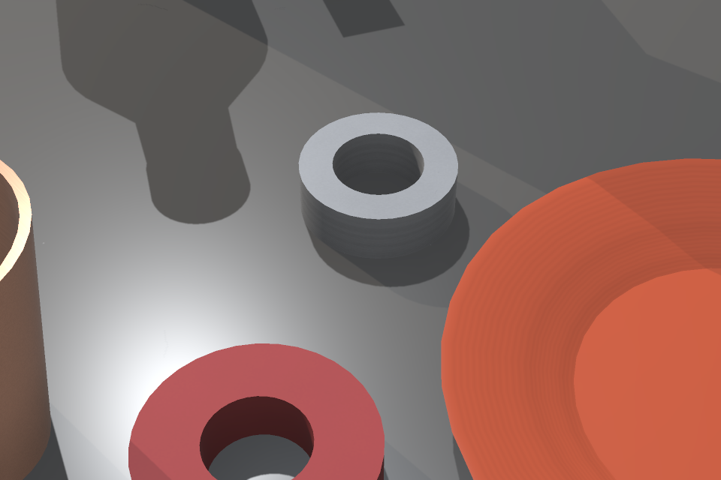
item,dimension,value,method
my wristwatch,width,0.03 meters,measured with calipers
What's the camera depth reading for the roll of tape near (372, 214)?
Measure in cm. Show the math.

Real size ≈ 5.3 cm
Endpoints: (300, 185), (456, 185)
Apparent size = 456 − 300 = 156 px
Focal length ≈ 1190 px
Distance from the camera = focal length × real size / apparent size = 1190 × 5.3 / 156 = 40.4 cm
